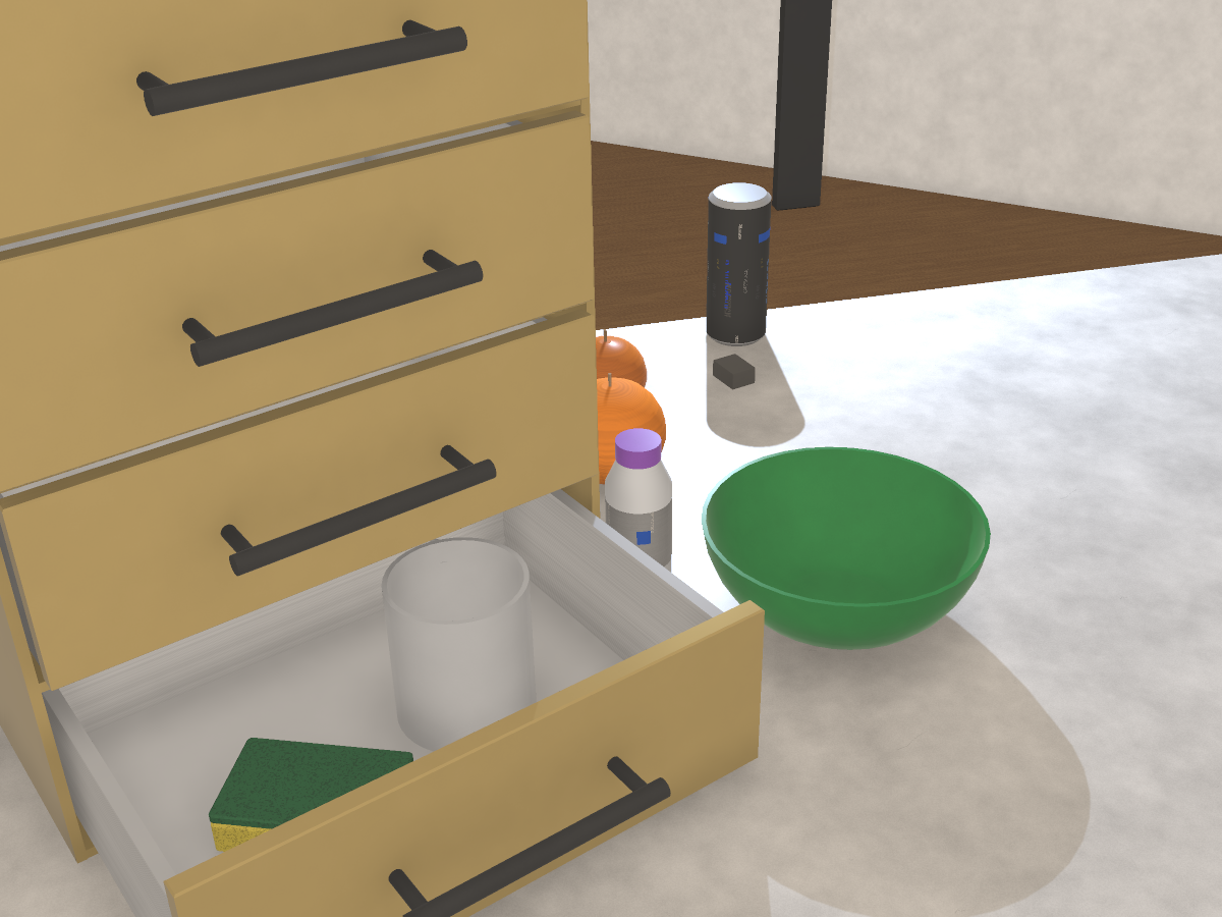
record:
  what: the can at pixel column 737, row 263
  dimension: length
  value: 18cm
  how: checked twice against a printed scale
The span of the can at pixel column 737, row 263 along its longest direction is 18cm.
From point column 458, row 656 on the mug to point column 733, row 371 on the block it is 63cm.
